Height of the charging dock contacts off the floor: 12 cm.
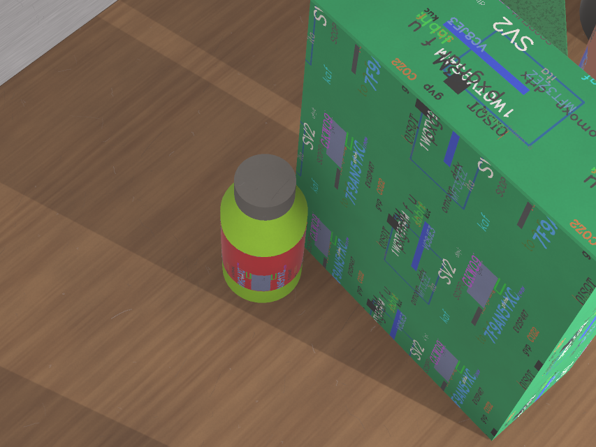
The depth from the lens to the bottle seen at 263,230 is 52 cm.
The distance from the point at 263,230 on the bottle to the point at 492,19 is 16 cm.
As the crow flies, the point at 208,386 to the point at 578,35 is 33 cm.
